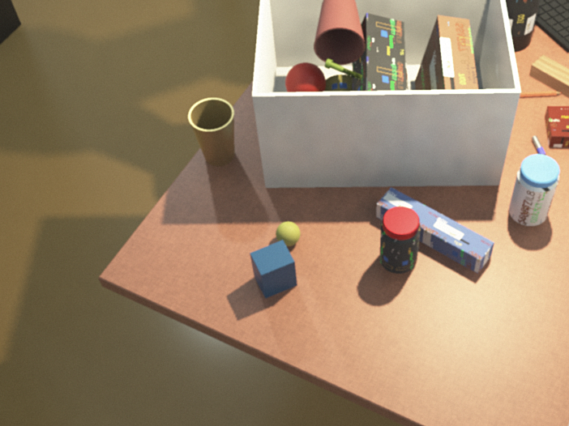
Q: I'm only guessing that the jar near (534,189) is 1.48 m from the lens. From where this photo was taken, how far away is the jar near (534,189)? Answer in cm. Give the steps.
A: True size ≈ 12.0 cm
Endpoints: (526, 224), (543, 154)
Size in pixels = √((543 − 526)² + (224 − 154)²) = 72 px
Focal length ≈ 820 px
Depth = focal length × true size / size in pixels = 820 × 12.0 / 72 = 136.7 cm
